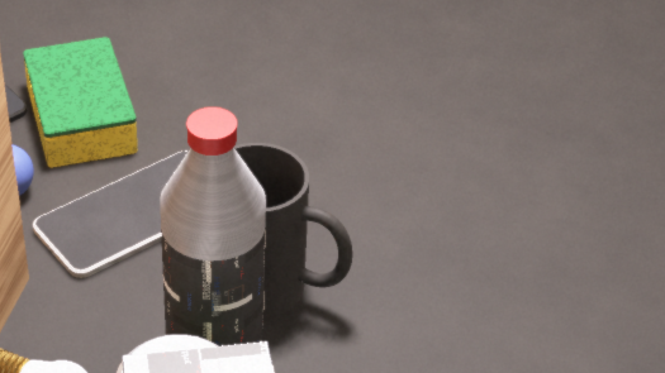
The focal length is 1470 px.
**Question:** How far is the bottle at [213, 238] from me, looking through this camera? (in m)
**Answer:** 0.896

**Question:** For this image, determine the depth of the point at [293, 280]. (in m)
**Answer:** 1.034

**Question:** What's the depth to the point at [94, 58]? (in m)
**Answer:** 1.197

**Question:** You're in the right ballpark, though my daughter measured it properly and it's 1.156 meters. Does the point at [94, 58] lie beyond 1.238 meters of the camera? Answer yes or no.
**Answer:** No.

